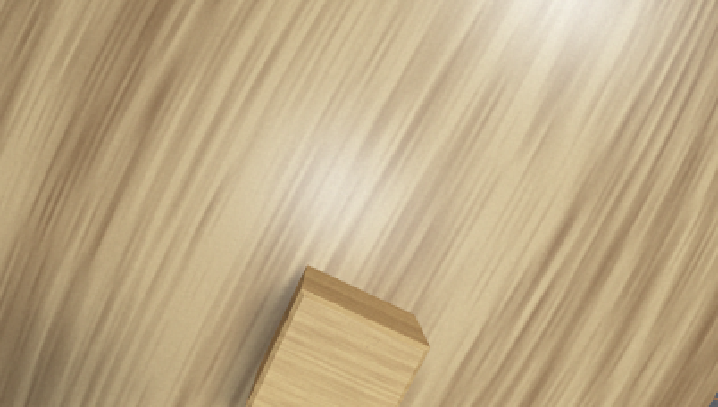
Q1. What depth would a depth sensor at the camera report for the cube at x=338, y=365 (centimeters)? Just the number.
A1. 18

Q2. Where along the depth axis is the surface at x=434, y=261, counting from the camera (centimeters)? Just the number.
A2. 22.1

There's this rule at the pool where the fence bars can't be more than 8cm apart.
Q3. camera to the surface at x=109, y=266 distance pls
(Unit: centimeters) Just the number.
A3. 21.7

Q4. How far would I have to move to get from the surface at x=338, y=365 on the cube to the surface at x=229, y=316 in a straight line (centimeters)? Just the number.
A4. 5.7

